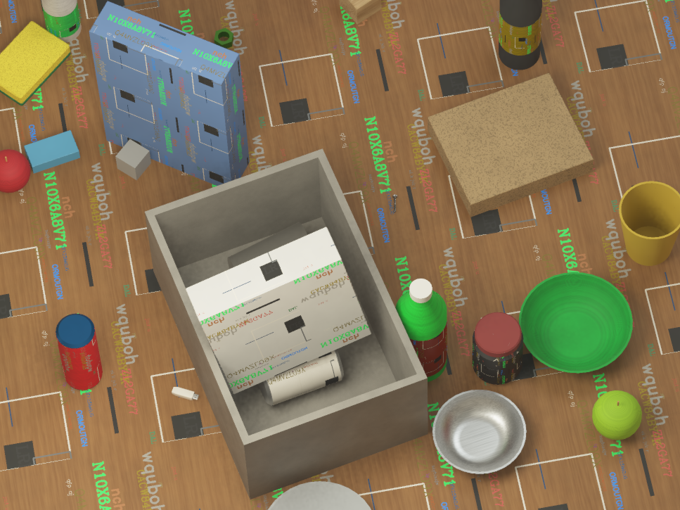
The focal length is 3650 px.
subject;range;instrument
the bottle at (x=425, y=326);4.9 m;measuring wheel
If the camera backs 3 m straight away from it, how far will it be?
7.9 m
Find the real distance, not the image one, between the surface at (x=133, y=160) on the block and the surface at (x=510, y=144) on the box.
about 0.53 m
